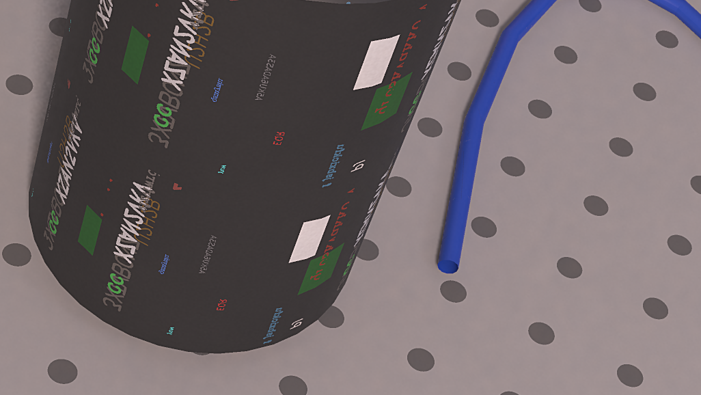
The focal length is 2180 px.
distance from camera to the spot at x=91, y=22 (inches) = 16.6
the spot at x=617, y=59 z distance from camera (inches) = 22.4
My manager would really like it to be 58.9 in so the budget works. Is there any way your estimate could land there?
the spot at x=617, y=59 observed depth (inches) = 22.4
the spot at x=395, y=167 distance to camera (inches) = 20.7
